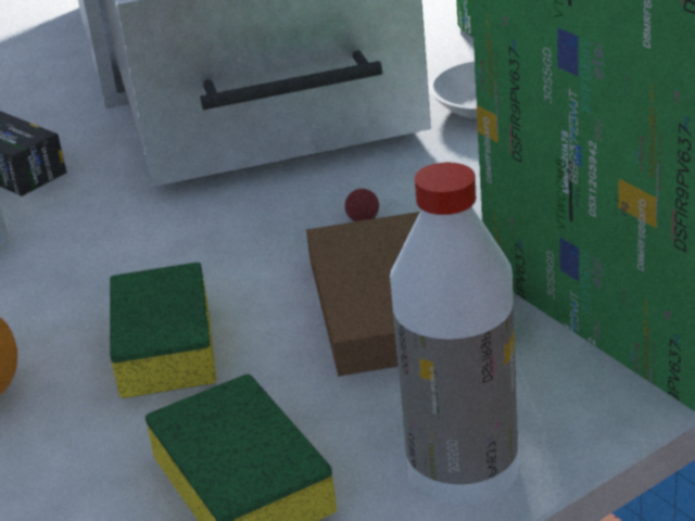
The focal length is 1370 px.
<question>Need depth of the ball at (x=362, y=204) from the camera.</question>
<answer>Roughly 0.991m from the viewpoint.</answer>
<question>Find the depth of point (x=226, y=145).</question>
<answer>1.055m from the camera.</answer>
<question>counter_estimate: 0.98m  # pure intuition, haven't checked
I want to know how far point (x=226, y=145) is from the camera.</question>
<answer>Roughly 1.055m from the viewpoint.</answer>
